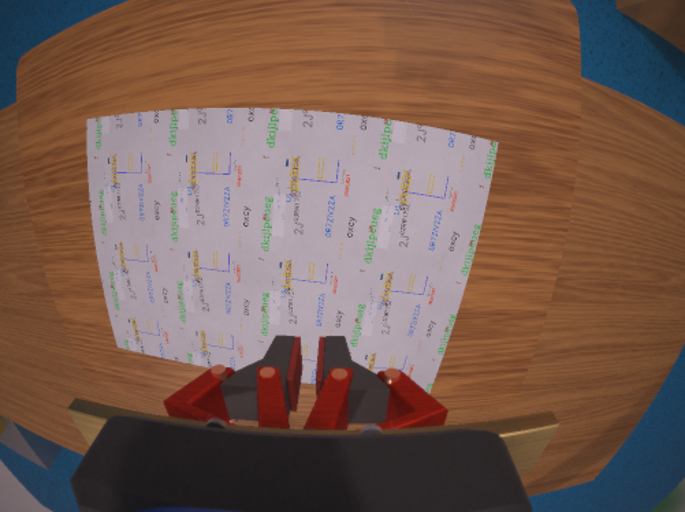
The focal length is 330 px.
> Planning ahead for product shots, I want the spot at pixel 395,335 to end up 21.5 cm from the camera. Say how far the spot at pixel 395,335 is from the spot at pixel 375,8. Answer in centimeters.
22.8
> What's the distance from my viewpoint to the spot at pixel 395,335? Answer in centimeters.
24.5
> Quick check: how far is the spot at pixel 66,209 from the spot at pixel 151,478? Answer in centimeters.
27.6
